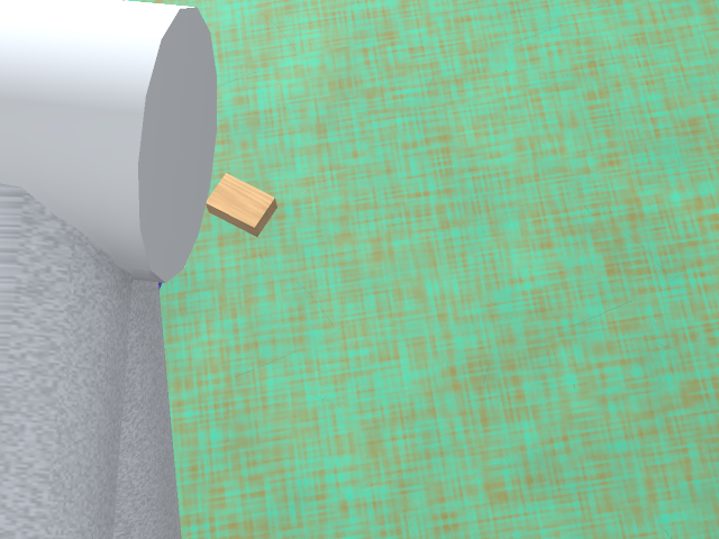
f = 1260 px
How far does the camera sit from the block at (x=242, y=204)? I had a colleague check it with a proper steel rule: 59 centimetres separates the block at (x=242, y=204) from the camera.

59 centimetres

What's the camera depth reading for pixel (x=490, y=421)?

55 centimetres

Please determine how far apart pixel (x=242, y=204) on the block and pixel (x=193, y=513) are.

14 centimetres

